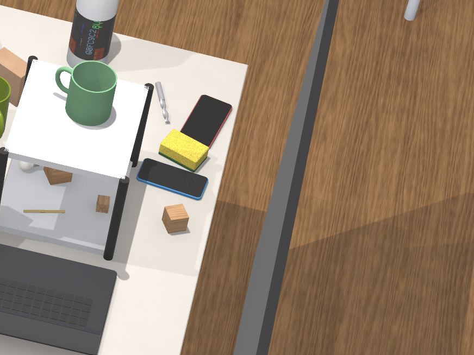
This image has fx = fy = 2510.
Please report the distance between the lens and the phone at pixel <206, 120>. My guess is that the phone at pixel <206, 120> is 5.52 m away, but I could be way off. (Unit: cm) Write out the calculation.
True size ≈ 7.5 cm
Edges: (191, 110), (221, 127)
Size in pixels = √((221 - 191)² + (127 - 110)²) = 34 px
Depth = focal length × true size / size in pixels = 2510 × 7.5 / 34 = 553.7 cm
